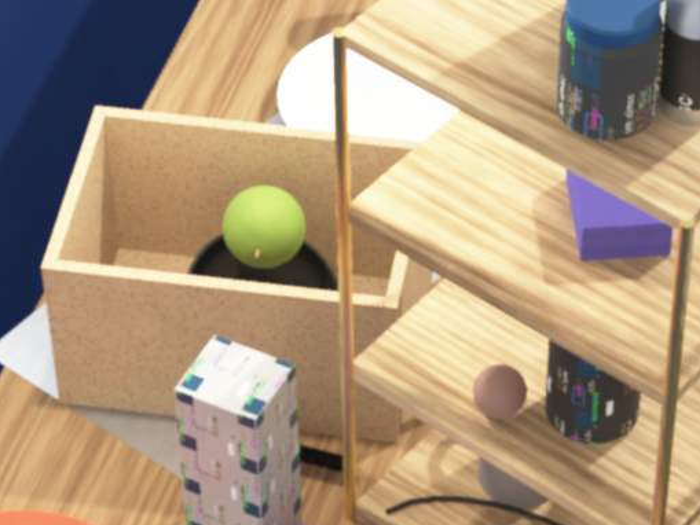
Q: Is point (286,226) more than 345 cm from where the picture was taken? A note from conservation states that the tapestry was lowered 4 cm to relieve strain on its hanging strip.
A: No.
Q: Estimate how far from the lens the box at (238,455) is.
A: Around 233 cm.
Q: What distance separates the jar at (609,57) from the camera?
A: Around 194 cm.
